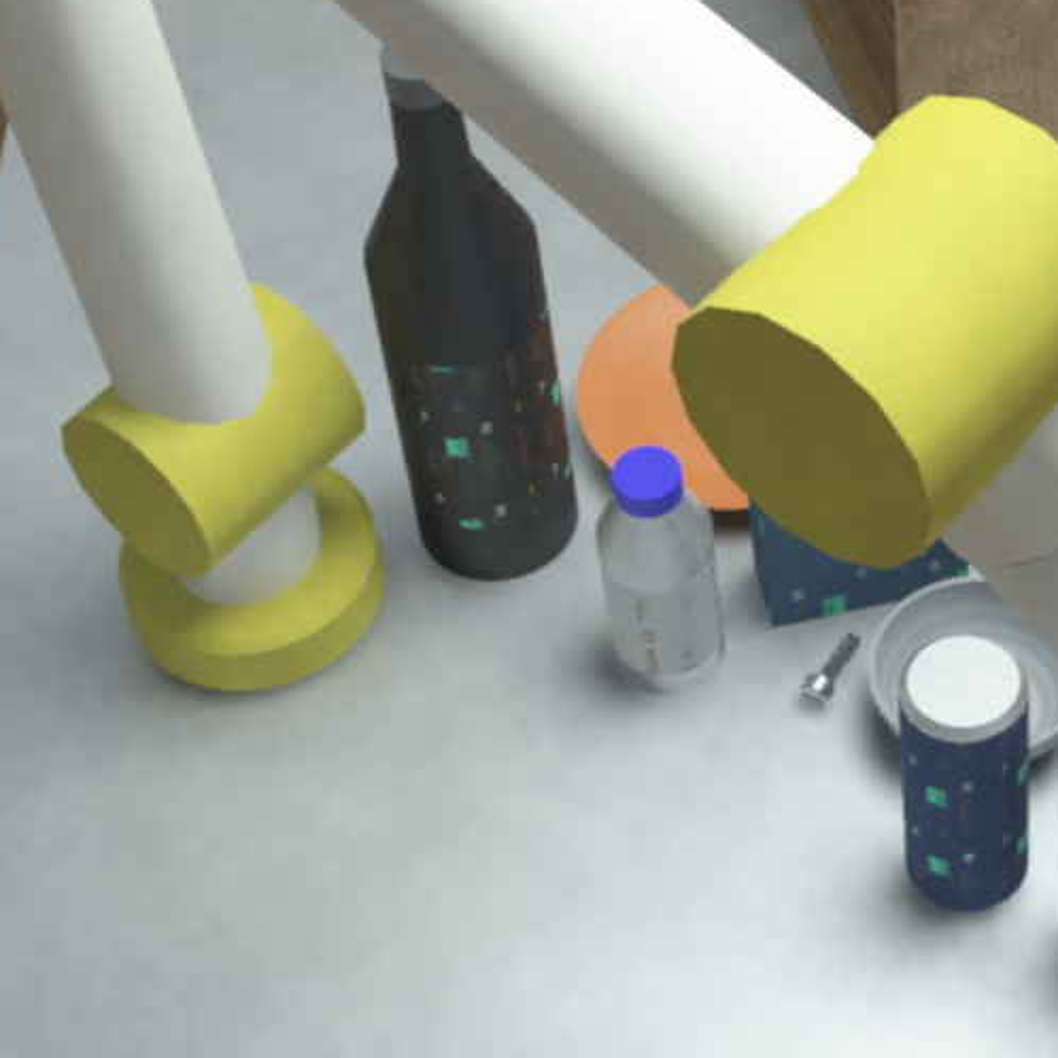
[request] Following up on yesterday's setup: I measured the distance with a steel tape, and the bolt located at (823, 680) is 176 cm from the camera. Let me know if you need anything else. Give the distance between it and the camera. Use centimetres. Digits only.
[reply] 176
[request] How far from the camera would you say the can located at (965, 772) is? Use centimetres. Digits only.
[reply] 159
